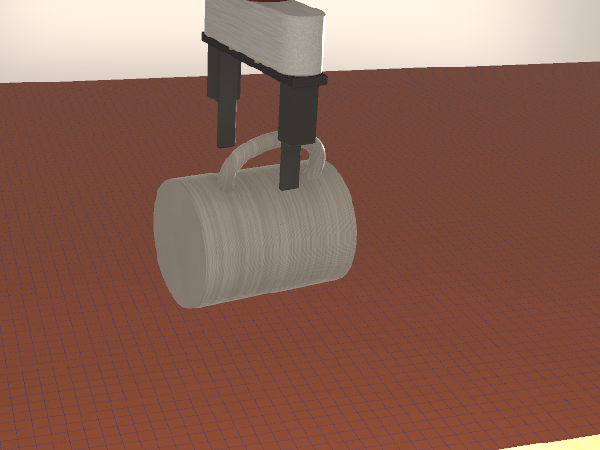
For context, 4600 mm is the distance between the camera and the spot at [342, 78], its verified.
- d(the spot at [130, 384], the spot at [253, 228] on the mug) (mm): 1710
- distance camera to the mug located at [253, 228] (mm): 587
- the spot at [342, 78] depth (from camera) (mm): 4600
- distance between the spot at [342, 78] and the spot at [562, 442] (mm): 3744
